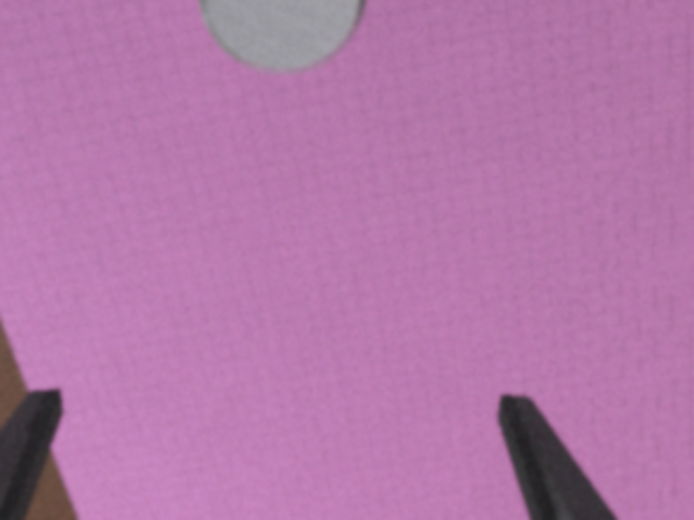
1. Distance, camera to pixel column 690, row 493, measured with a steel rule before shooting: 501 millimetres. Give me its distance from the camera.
501 millimetres
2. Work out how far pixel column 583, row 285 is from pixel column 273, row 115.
About 164 millimetres
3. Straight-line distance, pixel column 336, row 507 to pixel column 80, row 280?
About 181 millimetres
